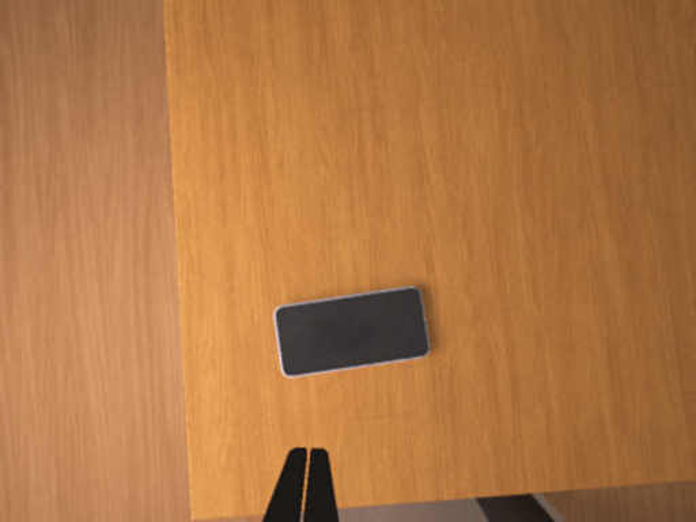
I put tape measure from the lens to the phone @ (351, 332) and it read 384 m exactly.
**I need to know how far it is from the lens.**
That 384 m doesn't fit this picture. I'd estimate 384 millimeters.

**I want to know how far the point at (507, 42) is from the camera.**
409 millimeters.

